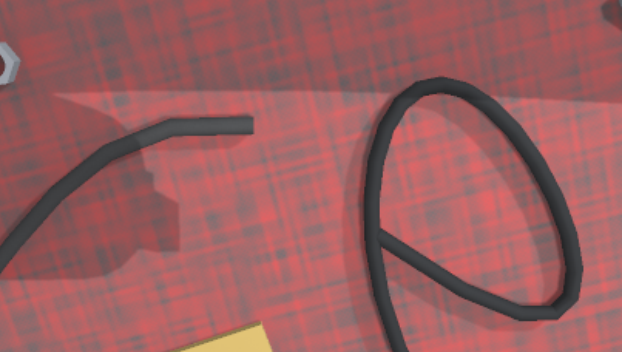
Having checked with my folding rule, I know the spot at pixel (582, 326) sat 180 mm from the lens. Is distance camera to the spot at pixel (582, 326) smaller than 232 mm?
Yes
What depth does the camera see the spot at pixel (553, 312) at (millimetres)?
The depth is 174 mm.
